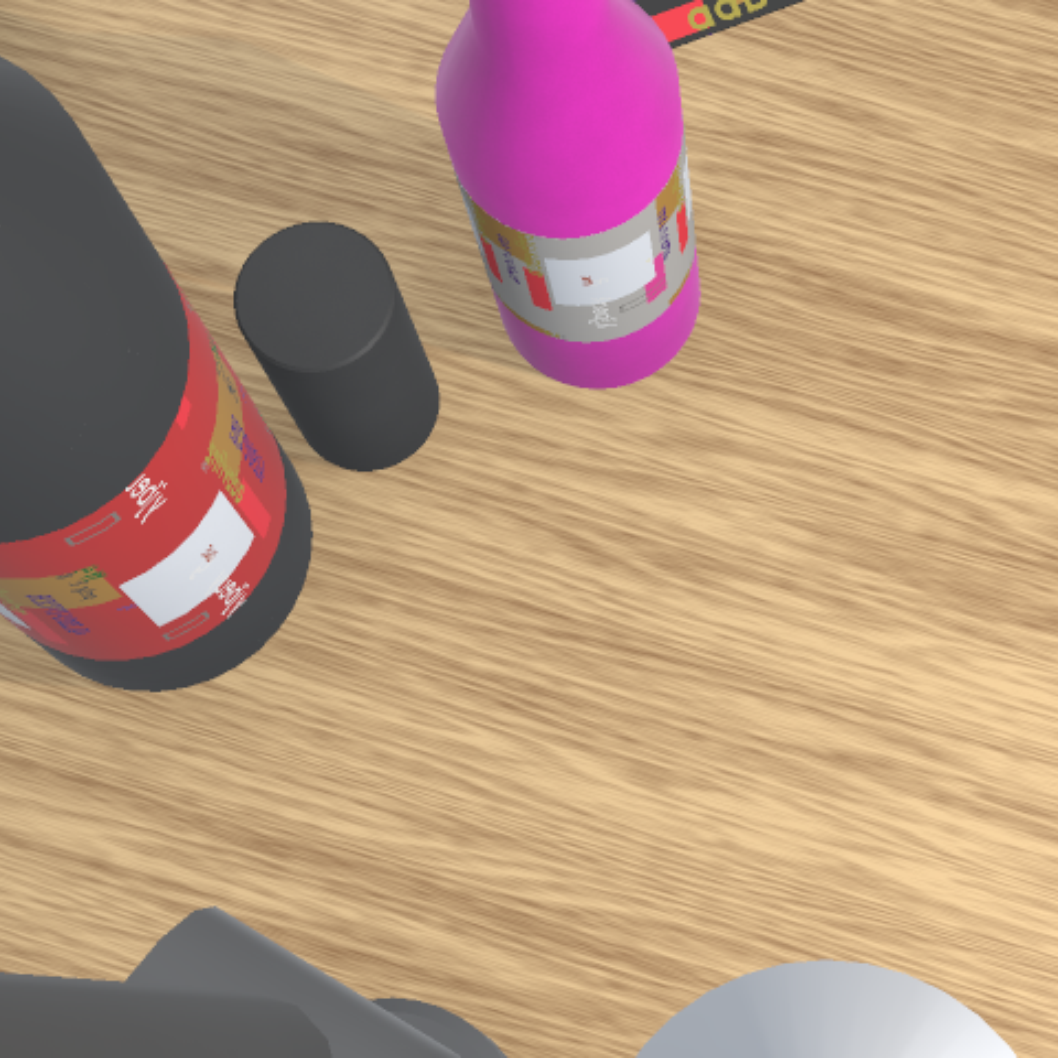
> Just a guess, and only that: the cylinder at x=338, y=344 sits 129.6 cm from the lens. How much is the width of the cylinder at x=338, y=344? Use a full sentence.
Width-wise, the cylinder at x=338, y=344 comes in at 4 cm.
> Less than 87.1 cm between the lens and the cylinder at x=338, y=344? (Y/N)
Y.
